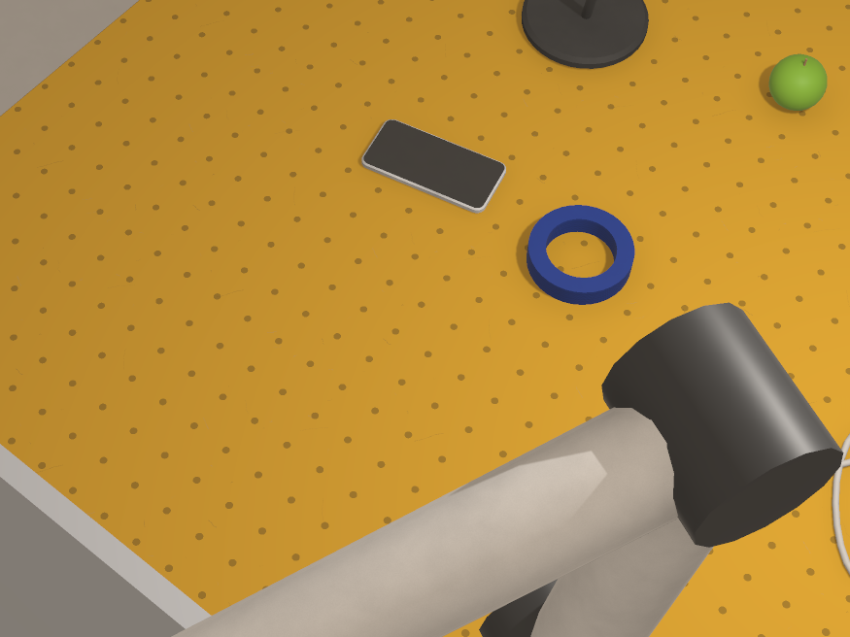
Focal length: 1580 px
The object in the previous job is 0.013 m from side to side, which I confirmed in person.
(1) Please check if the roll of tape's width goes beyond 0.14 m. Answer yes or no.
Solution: no
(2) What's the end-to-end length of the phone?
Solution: 0.15 m
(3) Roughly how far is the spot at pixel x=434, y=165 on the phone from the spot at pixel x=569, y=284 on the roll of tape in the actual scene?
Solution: 0.22 m
